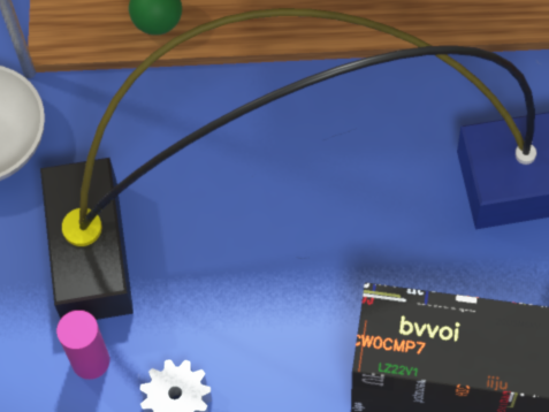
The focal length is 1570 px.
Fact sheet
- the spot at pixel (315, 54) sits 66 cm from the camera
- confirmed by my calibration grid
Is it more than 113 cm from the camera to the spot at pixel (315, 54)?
nope
